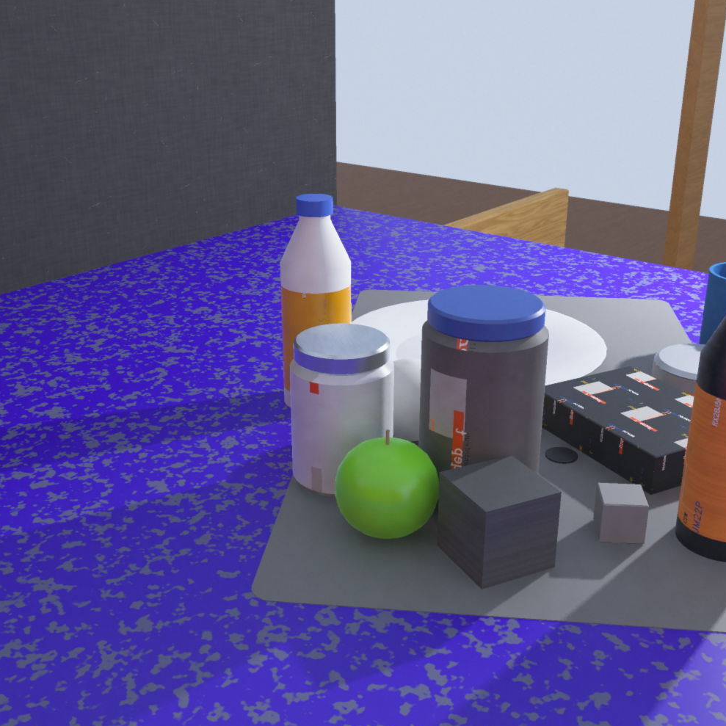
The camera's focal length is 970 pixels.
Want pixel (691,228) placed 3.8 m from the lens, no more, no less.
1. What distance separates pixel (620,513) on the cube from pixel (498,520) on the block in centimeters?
roughly 10.3 cm
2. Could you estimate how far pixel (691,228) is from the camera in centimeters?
roughly 308.1 cm
